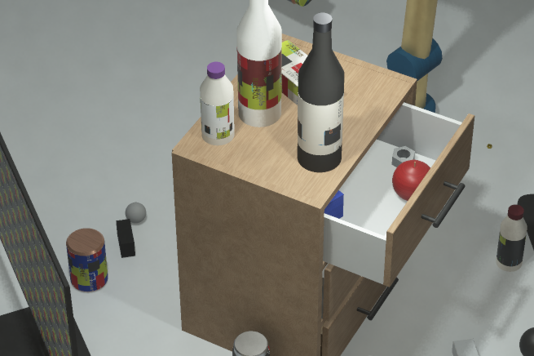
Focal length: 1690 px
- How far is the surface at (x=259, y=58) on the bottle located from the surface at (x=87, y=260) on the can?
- Just about 0.62 m.
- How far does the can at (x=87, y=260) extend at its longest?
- Roughly 0.12 m at its longest.
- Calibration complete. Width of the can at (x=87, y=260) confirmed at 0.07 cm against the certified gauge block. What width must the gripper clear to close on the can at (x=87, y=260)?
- I think there's been a mix-up: it looks like 0.07 m, not 0.07 cm.
